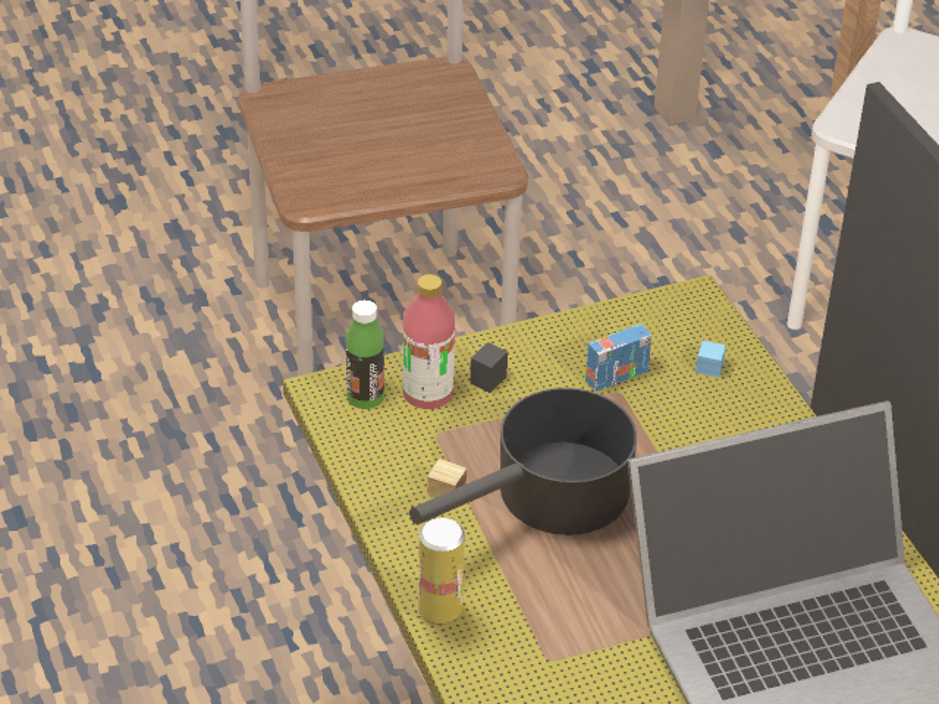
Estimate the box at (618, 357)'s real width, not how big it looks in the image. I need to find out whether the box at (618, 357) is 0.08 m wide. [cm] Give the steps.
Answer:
Depth ≈ 289.9 cm
Edge pixels: (586, 369), (651, 345)
Apparent size = √((651 − 586)² + (369 − 345)²) = 69 px
Focal length ≈ 2180 px
Real size = depth × apparent size / focal length = 289.9 × 69 / 2180 = 9.2 cm
